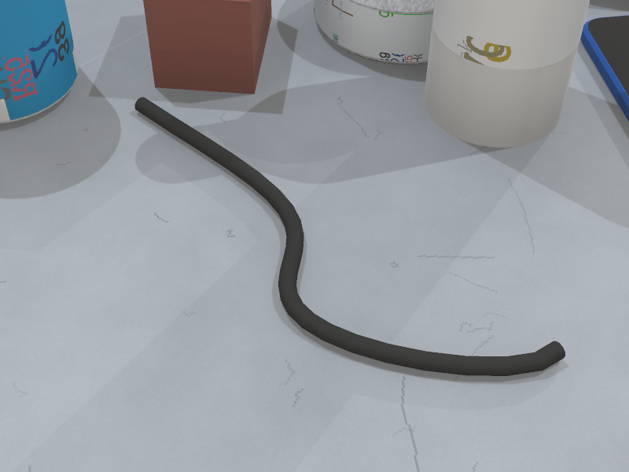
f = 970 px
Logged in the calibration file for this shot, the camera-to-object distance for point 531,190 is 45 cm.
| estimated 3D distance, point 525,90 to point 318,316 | 14.9 cm |
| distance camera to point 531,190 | 45 cm |
